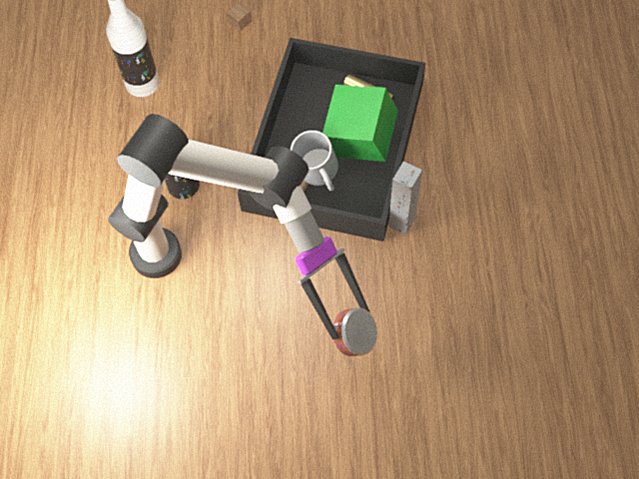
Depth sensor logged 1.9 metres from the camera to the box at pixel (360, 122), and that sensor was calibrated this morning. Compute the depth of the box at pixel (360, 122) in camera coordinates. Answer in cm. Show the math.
Distance ≈ 190.0 cm (given)
There's nothing to calculate: the depth is 190.0 cm.
